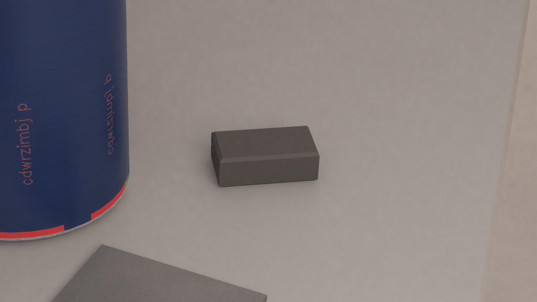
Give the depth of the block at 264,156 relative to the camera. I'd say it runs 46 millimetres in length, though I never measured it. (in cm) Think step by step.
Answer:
Physical size ≈ 3.8 cm
Edge pixels: (212, 159), (318, 152)
Apparent size = √((318 - 212)² + (159 - 152)²) = 106 px
Focal length ≈ 1290 px
Depth = focal length × physical size / apparent size = 1290 × 3.8 / 106 = 46.2 cm
